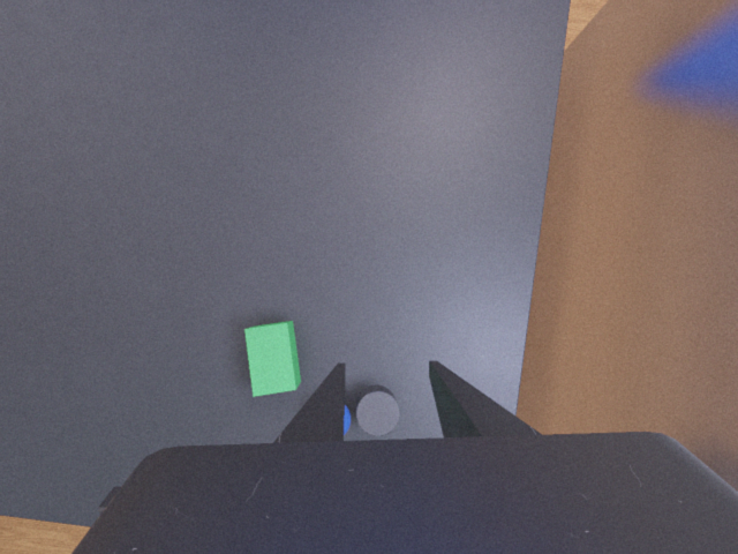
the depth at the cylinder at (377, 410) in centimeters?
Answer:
Depth: 37 cm.
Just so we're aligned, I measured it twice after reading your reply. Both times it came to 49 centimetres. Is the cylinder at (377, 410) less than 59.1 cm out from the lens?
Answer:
yes
